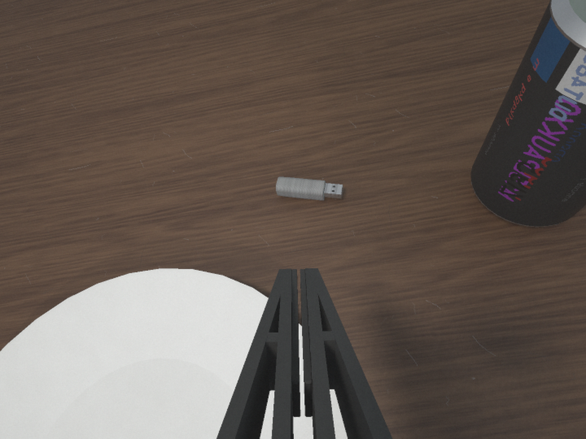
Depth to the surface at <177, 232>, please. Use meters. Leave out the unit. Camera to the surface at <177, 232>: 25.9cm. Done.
0.259
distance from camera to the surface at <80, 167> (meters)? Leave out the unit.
0.304
